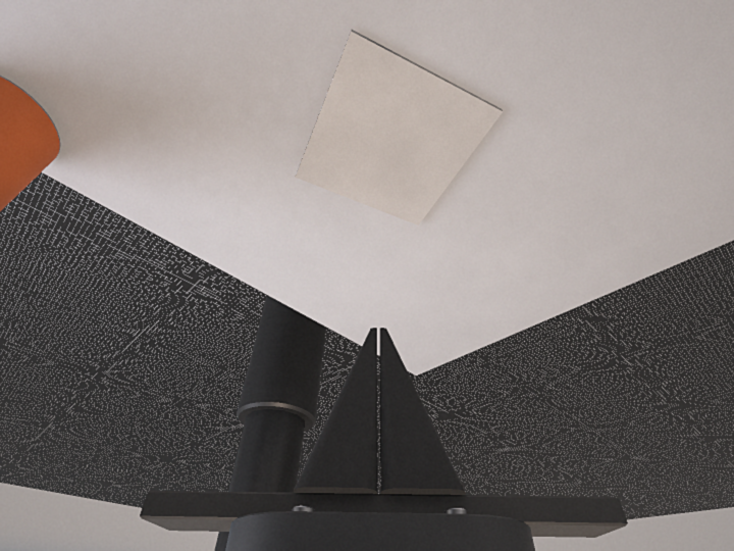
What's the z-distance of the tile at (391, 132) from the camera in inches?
7.9 inches
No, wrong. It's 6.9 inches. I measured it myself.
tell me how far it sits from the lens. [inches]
6.9 inches
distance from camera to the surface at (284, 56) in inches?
6.1 inches
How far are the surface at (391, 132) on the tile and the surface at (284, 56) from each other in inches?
2.1 inches
